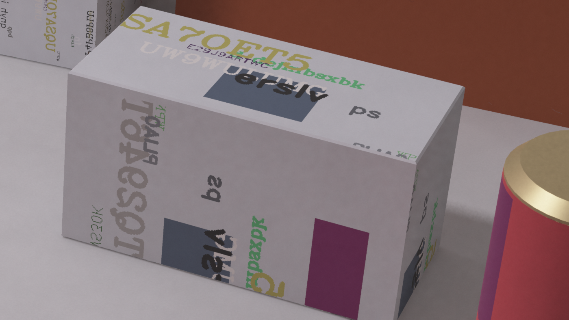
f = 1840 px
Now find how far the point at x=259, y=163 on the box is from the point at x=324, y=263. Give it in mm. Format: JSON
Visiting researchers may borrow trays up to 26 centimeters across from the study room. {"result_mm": 45}
